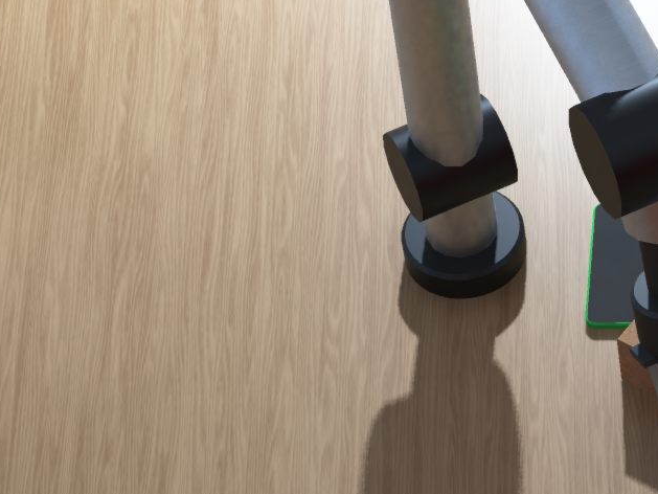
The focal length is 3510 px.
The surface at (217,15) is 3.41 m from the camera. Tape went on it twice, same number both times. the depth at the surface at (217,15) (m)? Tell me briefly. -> 3.41 m, as you mentioned.
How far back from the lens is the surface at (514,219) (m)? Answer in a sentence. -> That's 3.14 m.
